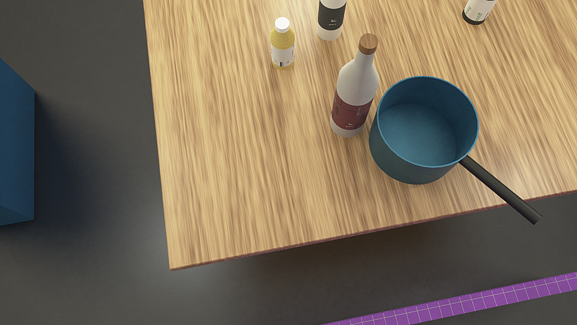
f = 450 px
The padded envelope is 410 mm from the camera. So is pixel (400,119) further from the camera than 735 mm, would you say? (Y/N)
Y

